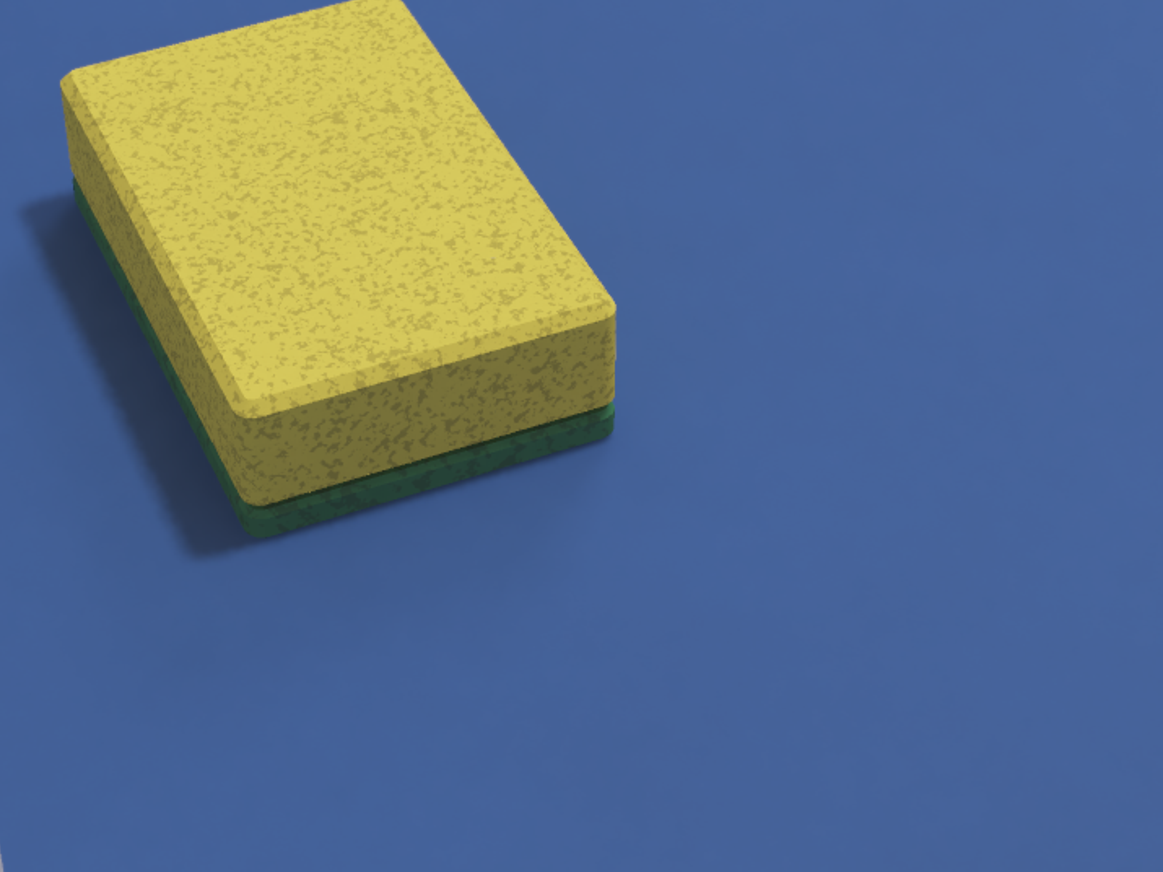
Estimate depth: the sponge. 20 in
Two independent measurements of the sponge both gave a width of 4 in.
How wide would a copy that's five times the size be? 20 in
